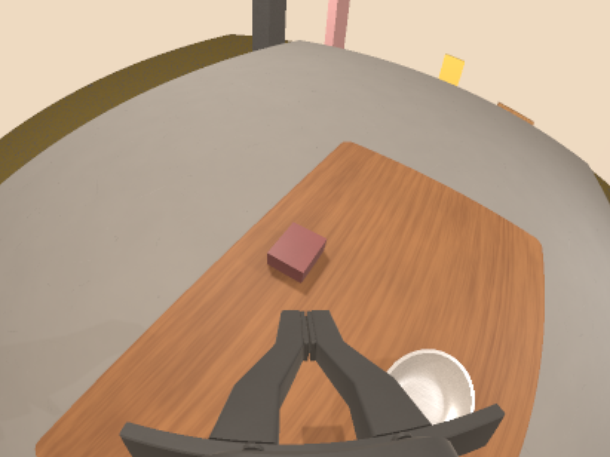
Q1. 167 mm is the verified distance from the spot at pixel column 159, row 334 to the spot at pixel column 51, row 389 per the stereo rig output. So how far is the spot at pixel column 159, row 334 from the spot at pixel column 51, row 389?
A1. 167 mm

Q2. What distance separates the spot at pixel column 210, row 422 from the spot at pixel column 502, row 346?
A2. about 355 mm

